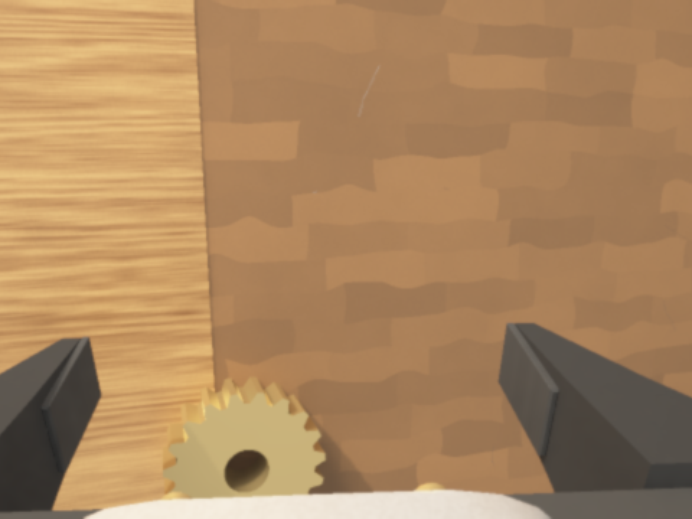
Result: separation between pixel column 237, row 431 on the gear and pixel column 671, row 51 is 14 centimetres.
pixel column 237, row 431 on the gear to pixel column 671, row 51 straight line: 14 centimetres
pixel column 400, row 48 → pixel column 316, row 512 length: 10 centimetres
